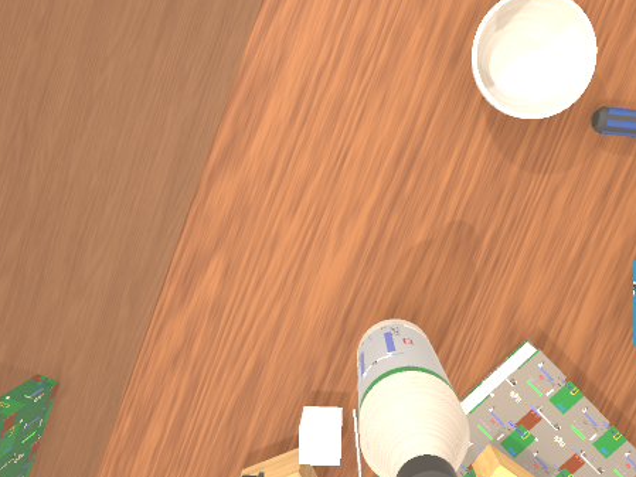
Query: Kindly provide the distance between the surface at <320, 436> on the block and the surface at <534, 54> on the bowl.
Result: Approx. 33.6 centimetres
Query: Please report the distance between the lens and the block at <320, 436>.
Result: Approx. 37.2 centimetres
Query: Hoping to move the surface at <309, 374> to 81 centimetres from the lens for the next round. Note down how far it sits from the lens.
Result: Approx. 40.1 centimetres
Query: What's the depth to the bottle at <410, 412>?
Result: Approx. 24.7 centimetres
